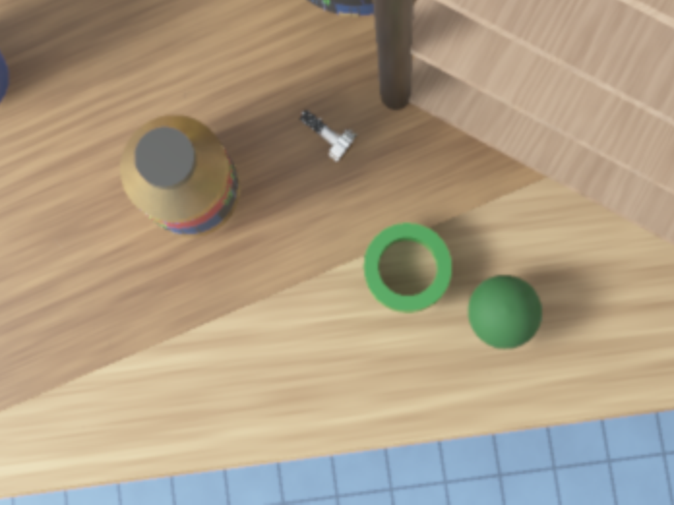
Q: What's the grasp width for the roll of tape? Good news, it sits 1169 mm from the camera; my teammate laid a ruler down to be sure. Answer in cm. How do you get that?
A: Distance from the camera = 116.9 cm (given)
Opposite edges: (365, 267), (450, 267)
Size in pixels = 450 - 365 = 85 px
Focal length ≈ 1770 px
True size = distance from the camera · size in pixels / focal length = 116.9 · 85 / 1770 = 5.6 cm
